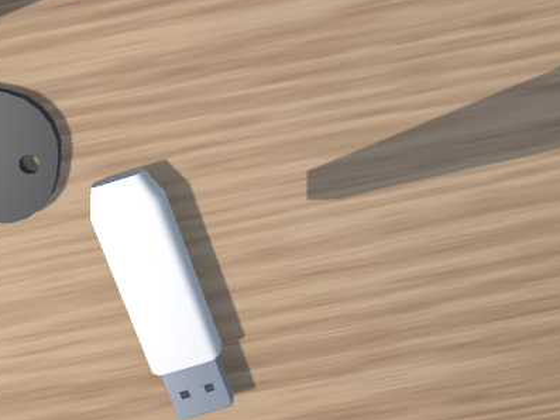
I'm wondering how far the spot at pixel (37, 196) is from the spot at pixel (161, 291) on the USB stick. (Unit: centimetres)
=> 3.1 cm
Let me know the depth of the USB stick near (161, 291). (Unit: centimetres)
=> 16.9 cm
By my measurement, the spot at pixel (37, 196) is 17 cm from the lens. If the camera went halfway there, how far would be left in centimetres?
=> 8.5 cm
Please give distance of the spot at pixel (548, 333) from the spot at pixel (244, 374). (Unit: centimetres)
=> 6.6 cm
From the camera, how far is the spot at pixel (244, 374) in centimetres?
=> 18.6 cm
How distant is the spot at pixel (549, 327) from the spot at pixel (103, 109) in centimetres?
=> 10.5 cm
